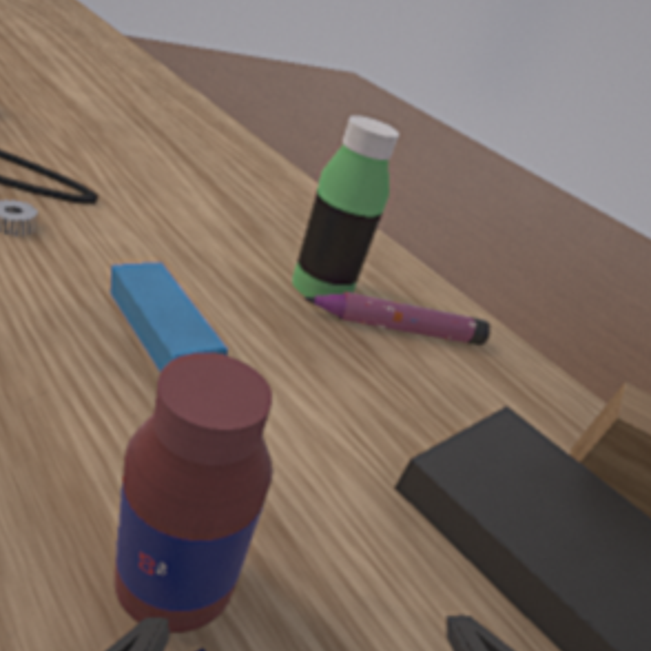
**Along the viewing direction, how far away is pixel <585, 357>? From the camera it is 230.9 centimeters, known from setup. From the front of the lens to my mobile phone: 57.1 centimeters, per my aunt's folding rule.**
That's 230.9 centimeters.

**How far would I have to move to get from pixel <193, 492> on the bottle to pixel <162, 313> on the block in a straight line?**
I get 16 centimeters.

